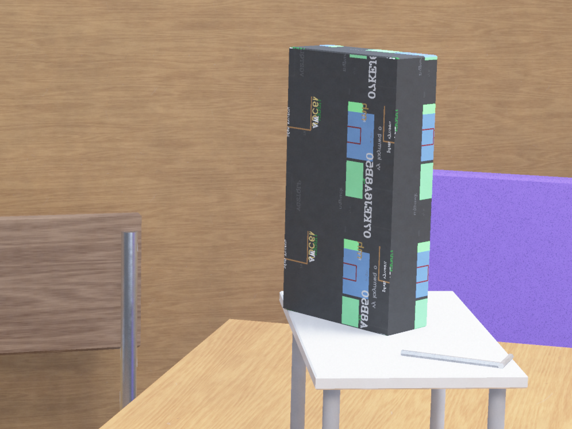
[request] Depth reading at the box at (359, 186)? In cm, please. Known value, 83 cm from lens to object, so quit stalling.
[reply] 83
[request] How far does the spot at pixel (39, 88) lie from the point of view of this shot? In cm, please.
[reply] 235.2
